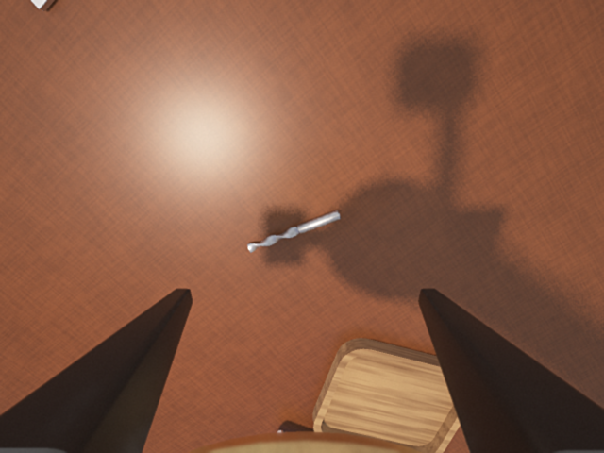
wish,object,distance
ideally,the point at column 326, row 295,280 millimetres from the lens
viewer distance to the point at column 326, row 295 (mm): 247
